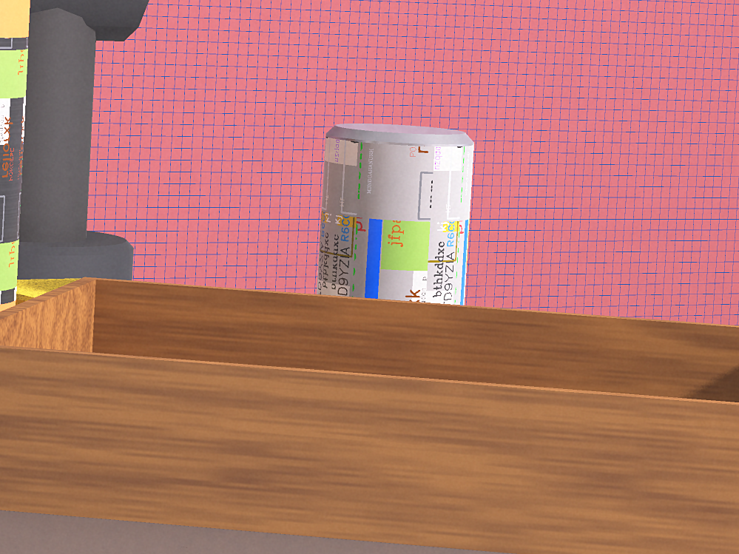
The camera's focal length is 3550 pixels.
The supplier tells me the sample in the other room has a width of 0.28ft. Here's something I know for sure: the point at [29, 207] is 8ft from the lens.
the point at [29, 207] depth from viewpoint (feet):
8
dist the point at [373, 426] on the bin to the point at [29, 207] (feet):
3
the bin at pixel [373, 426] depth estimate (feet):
5
